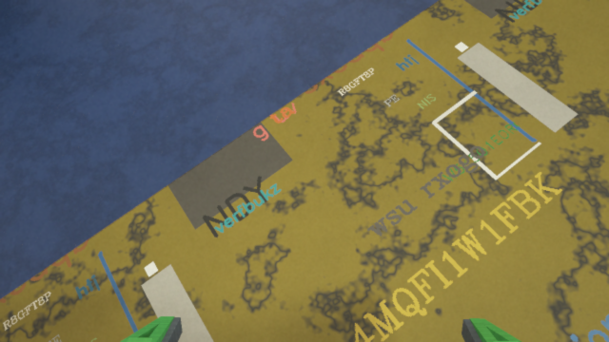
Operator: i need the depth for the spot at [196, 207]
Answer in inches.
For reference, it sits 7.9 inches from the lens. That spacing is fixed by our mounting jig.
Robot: 7.9 inches
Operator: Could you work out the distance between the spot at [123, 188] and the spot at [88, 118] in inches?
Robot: about 12.9 inches
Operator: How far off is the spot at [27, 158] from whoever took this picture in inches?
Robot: about 51.3 inches
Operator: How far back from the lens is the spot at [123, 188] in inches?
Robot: about 47.4 inches
